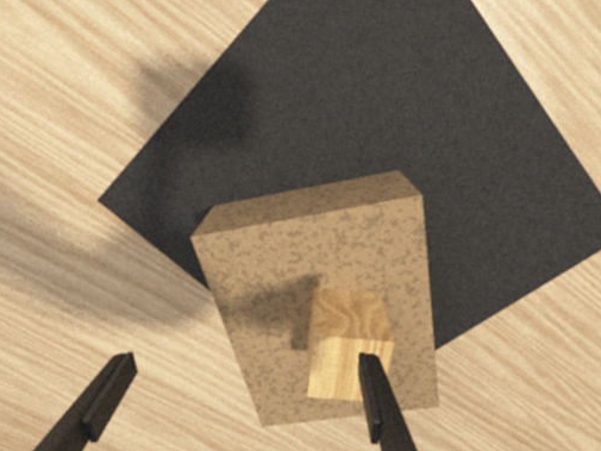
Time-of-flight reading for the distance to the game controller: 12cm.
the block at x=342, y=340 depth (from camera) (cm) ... 15
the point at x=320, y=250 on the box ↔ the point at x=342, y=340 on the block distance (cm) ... 4
